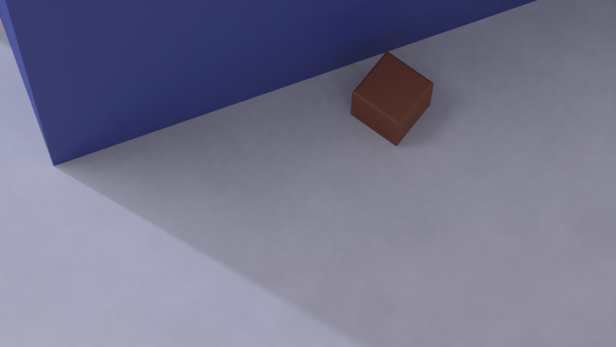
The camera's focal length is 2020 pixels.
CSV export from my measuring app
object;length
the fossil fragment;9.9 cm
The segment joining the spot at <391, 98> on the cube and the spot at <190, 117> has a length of 11.7 cm.
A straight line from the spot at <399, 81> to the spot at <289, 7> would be 9.3 cm long.
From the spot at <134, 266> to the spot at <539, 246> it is 22.6 cm.
